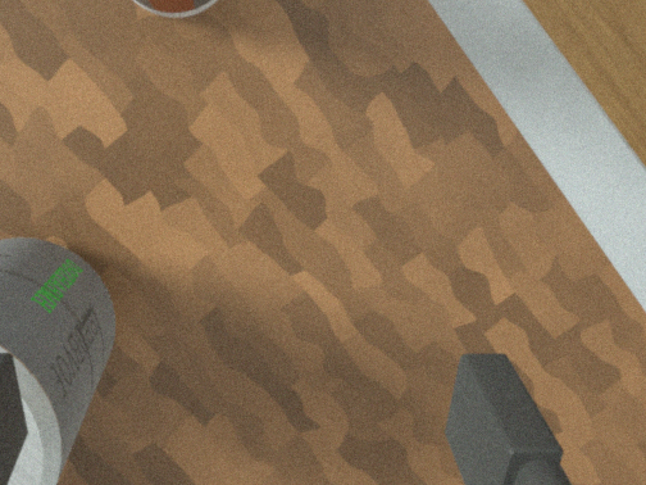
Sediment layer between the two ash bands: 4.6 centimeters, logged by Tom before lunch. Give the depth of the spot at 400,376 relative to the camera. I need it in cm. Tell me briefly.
The camera is 30.1 cm from the spot at 400,376.

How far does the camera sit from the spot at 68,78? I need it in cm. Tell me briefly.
Roughly 25.1 cm.

